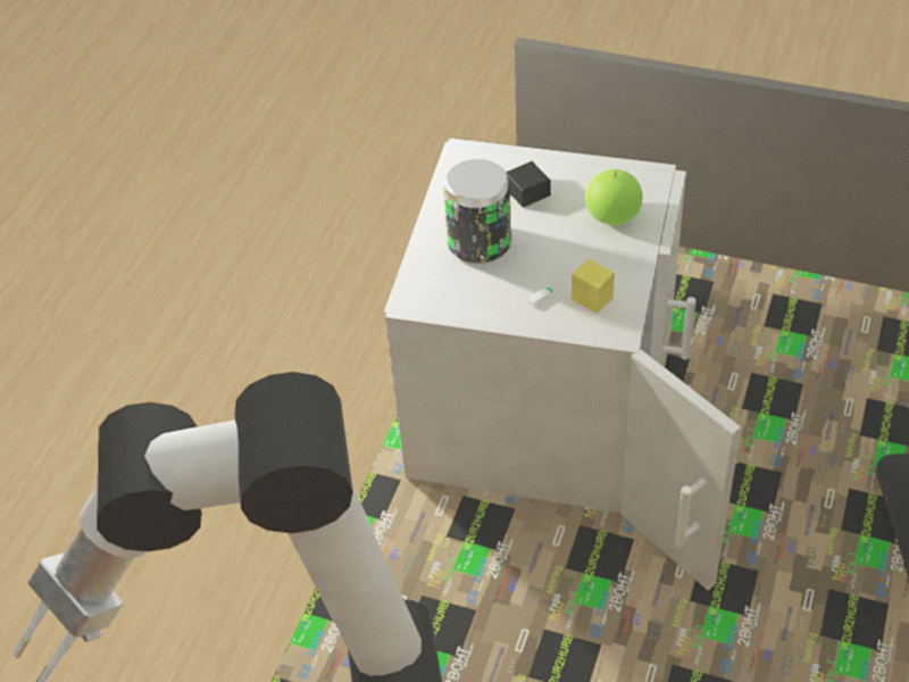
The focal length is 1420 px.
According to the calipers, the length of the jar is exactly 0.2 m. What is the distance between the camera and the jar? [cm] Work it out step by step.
Physical span ~ 20.0 cm (as stated)
Endpoints: (476, 158), (478, 263)
Apparent span = sqrt((478 - 476)**2 + (263 - 158)**2) = 105 px
Depth = focal length * physical span / apparent span = 1420 * 20.0 / 105 = 270.5 cm
